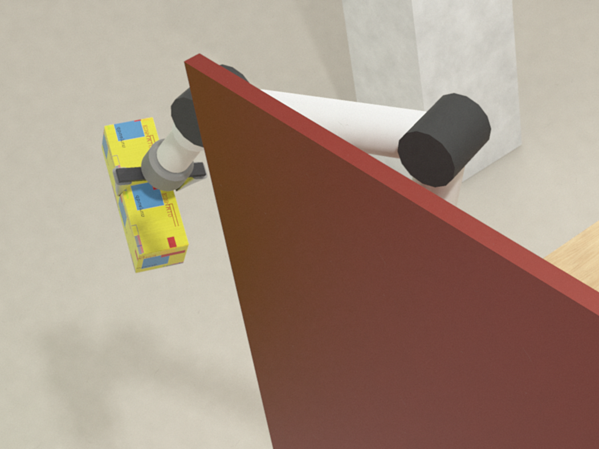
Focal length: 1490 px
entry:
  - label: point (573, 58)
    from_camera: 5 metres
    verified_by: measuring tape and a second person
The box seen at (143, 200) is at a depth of 2.6 metres.
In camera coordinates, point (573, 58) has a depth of 5 metres.
